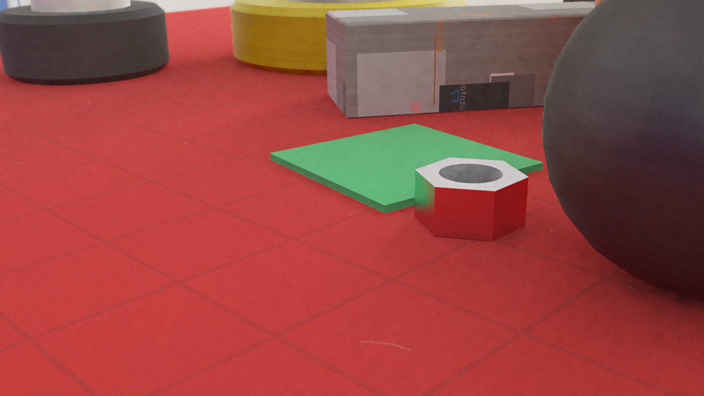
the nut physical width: 29 mm
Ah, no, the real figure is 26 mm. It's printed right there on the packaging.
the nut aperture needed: 26 mm
